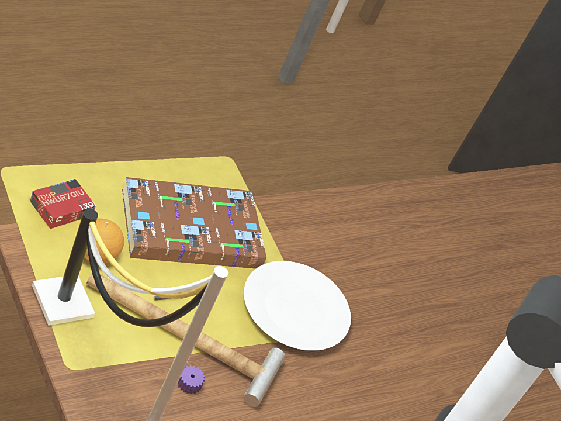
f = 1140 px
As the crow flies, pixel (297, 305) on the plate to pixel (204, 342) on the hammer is 0.21 m.
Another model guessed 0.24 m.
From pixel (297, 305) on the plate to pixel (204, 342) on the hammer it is 0.21 m.
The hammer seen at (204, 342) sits 1.79 m from the camera.
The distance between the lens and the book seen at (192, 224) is 1.95 m.
